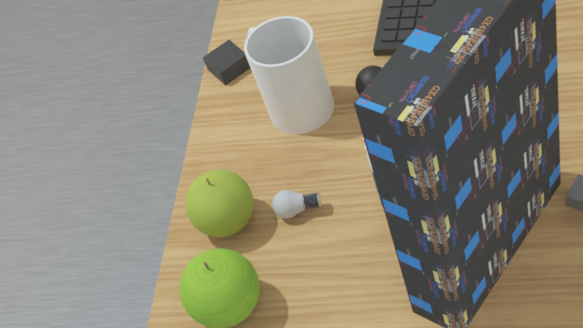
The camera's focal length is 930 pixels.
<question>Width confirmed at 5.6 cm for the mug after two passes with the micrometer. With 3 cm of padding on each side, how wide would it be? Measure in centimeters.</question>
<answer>It works out to 11.6 cm.</answer>
